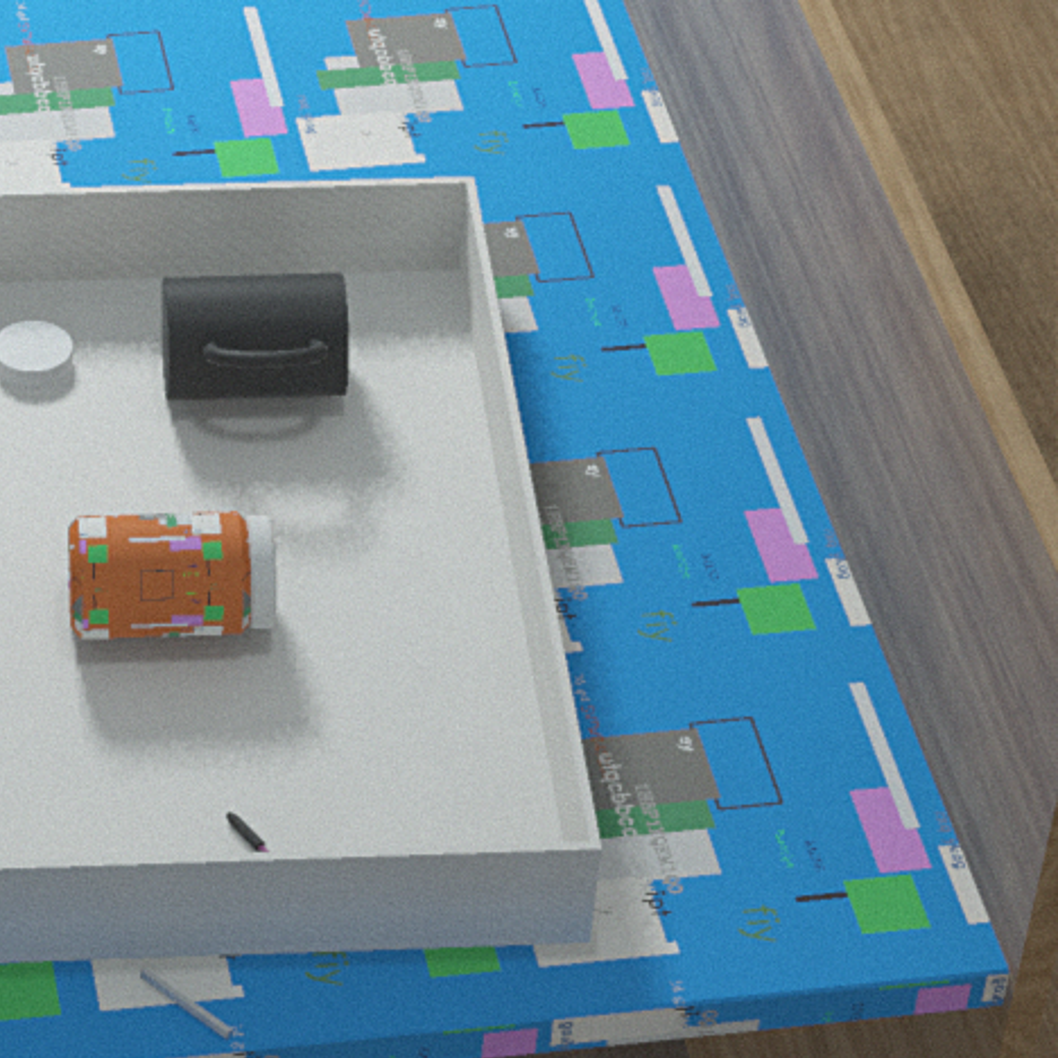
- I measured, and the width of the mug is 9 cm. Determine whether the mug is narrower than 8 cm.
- no
